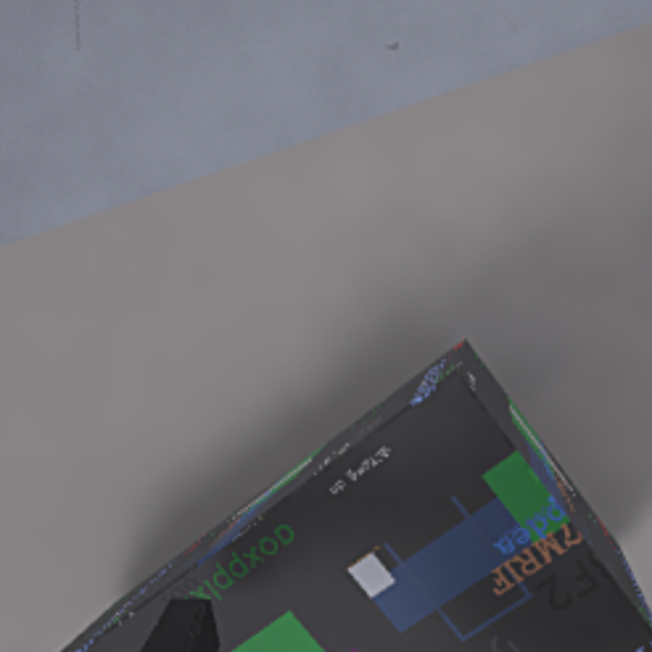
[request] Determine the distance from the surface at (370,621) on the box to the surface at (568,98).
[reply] roughly 15.6 cm
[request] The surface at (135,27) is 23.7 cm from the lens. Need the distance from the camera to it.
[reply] 23.7 cm
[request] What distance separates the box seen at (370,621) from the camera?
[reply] roughly 16 cm
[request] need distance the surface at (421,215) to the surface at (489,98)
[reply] roughly 3.8 cm
